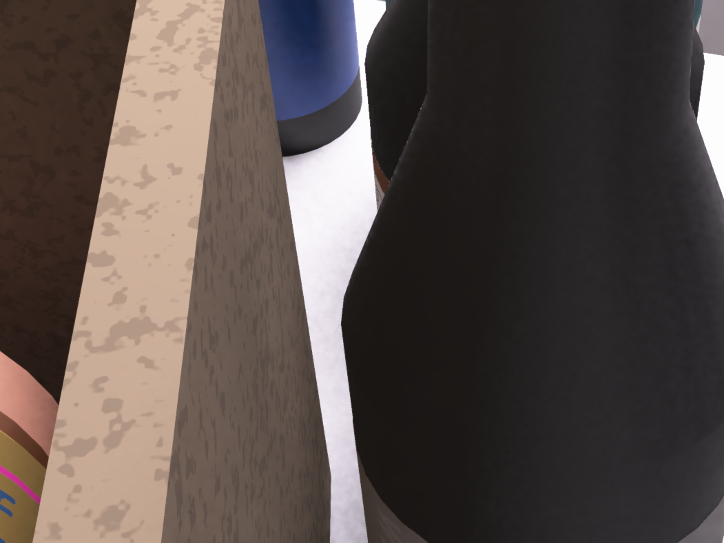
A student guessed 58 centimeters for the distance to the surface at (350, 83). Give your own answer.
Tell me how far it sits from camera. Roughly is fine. approximately 43 centimeters
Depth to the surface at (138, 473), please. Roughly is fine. approximately 15 centimeters
